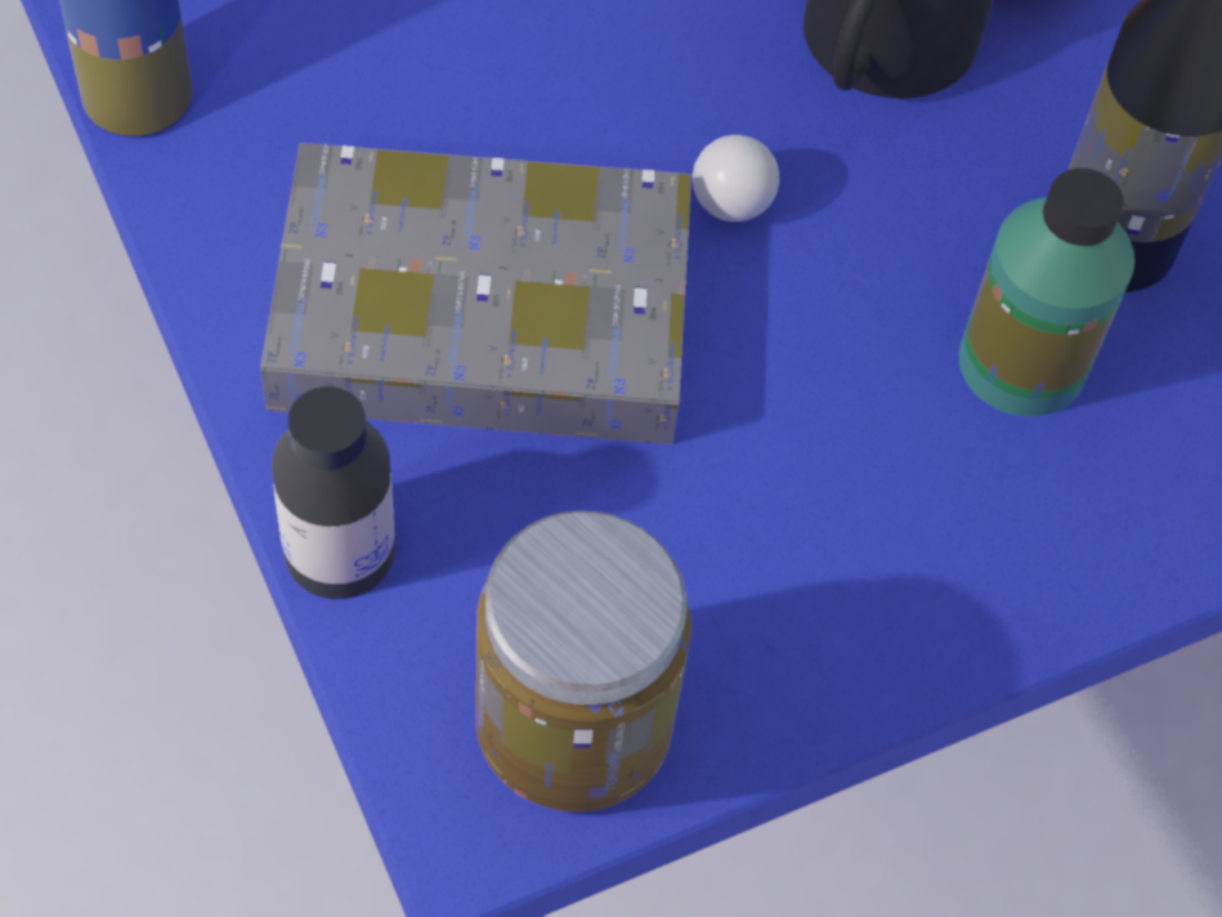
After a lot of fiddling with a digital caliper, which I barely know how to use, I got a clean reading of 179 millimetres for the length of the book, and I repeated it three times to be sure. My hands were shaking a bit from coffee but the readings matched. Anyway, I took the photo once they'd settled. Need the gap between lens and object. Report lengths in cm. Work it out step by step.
True size ≈ 17.9 cm, as given
Edge pixels: (277, 275), (682, 309)
Apparent size = √((682 - 277)² + (309 - 275)²) = 406 px
Focal length ≈ 2260 px
Distance from the camera = focal length × true size / apparent size = 2260 × 17.9 / 406 = 99.6 cm
